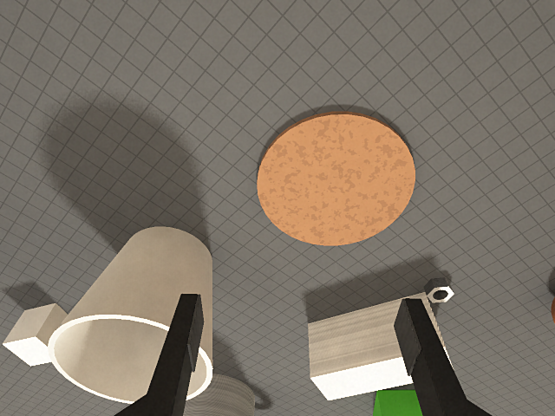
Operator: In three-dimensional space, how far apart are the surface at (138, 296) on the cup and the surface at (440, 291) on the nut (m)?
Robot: My estimate is 0.205 m.
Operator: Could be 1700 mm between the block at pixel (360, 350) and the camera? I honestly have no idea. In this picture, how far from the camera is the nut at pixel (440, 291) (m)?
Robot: 0.278 m.
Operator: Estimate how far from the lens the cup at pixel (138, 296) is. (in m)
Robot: Maybe 0.192 m.
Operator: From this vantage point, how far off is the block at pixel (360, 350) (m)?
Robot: I'd say 0.27 m.
